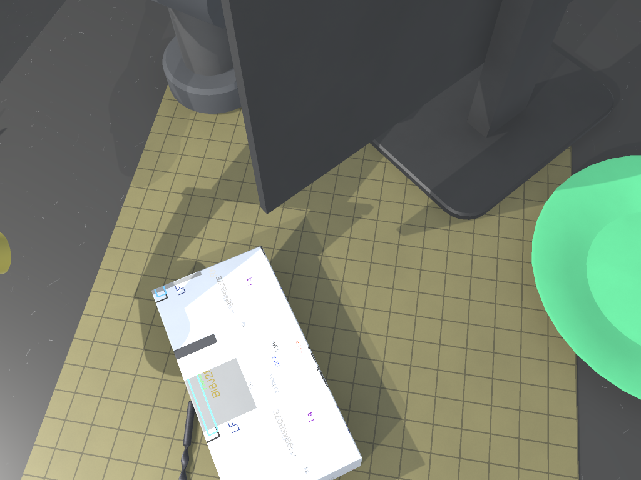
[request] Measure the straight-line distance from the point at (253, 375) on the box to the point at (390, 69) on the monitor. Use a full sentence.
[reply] As the crow flies, the point at (253, 375) on the box to the point at (390, 69) on the monitor is 0.239 metres.
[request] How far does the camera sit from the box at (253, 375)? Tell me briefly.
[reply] The depth of the box at (253, 375) is 0.461 metres.
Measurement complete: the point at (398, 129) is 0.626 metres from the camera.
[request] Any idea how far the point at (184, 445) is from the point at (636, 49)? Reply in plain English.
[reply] Straight-line distance, the point at (184, 445) to the point at (636, 49): 0.612 metres.
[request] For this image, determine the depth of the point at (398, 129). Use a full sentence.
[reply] The z-distance from the camera to the point at (398, 129) is 0.626 metres.
